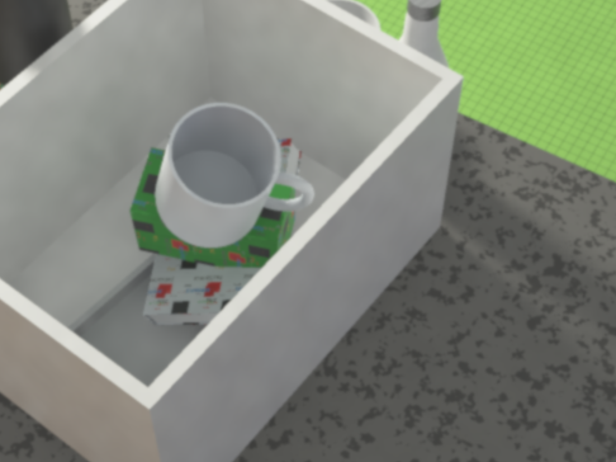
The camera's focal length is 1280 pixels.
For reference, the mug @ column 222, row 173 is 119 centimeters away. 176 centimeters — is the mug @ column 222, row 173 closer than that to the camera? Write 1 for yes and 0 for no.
1
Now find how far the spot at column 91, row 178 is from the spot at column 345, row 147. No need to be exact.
It comes to 27 centimeters.
